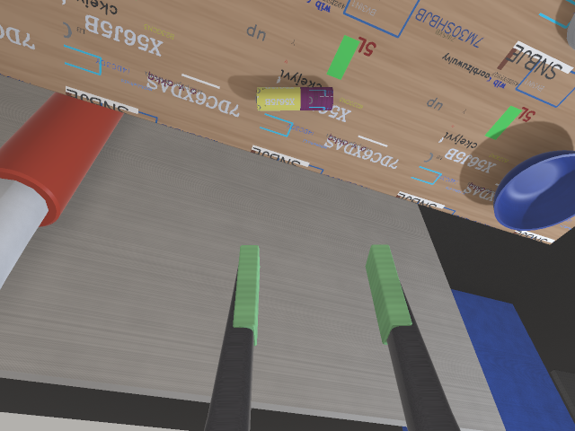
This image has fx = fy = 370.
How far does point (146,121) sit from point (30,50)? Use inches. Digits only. 14.7
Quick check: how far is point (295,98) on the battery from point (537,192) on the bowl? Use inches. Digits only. 12.5
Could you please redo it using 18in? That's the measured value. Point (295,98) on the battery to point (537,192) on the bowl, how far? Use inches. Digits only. 18
